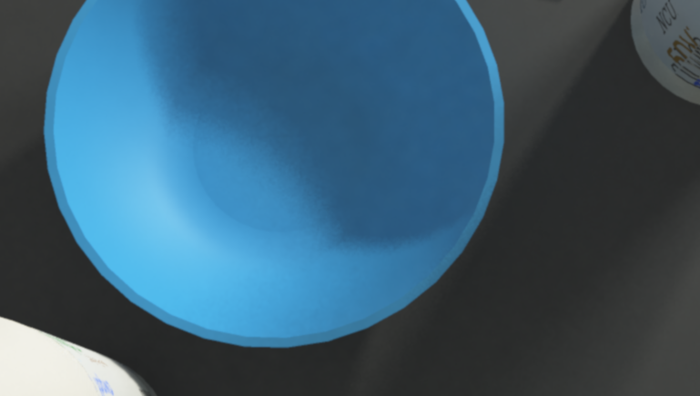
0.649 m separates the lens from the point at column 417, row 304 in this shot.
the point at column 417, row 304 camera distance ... 0.649 m
